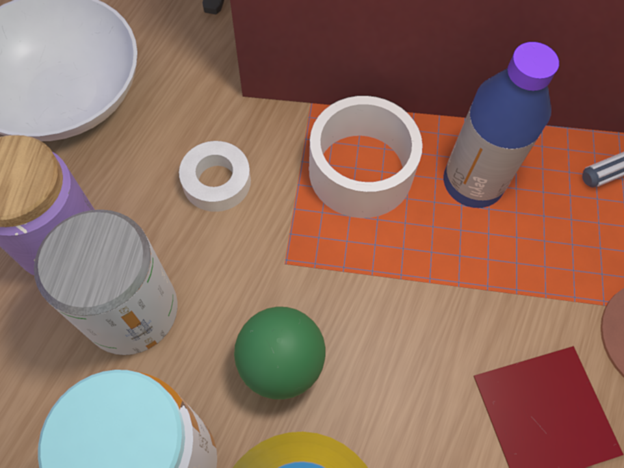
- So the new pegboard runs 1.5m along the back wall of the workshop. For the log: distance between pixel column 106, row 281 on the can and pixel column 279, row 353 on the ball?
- About 0.123m
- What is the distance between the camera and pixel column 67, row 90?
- About 0.593m
